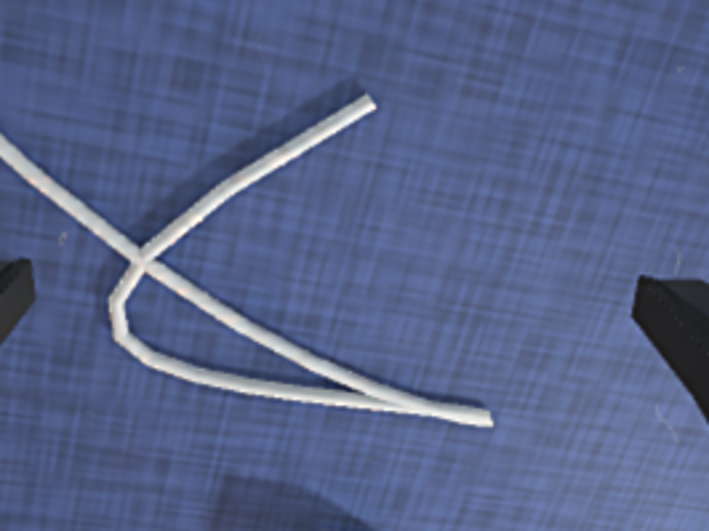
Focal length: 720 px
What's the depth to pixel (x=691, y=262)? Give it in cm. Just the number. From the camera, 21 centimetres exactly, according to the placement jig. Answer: 21
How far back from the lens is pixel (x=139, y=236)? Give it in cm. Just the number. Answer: 18
